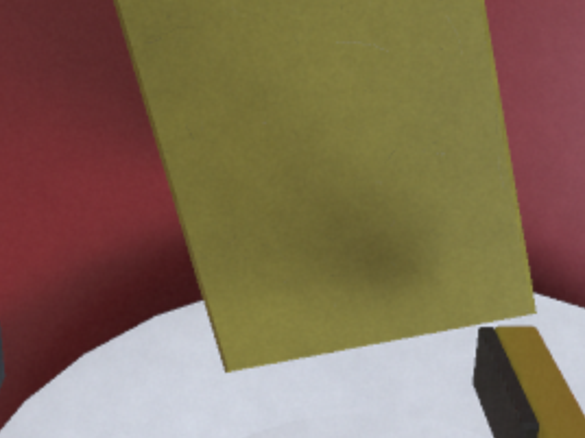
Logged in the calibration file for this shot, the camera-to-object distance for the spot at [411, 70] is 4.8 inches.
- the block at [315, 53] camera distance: 4.7 inches
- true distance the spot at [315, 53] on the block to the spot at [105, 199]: 4.1 inches
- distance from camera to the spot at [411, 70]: 4.8 inches
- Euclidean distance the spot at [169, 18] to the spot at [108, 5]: 3.1 inches
